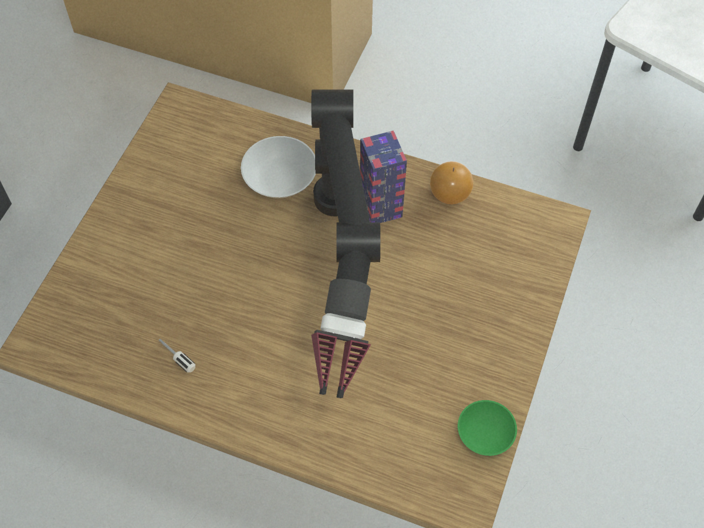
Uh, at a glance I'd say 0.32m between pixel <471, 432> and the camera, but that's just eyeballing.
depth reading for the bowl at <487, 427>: 1.73m
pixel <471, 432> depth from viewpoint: 1.72m
